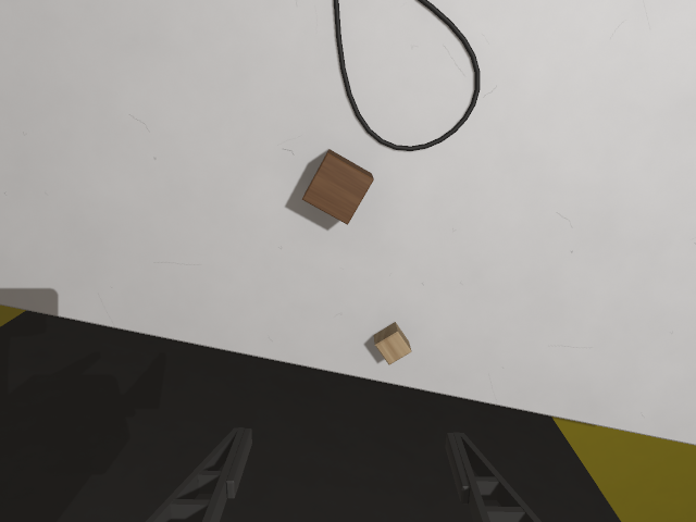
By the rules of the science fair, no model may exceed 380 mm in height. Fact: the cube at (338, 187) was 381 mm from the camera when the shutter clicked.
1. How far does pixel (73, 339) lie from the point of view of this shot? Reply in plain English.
That's 1131 mm.
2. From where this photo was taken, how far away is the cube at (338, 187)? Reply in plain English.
No need to estimate: it's 381 mm.
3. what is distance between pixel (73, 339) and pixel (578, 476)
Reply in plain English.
It comes to 1112 mm.
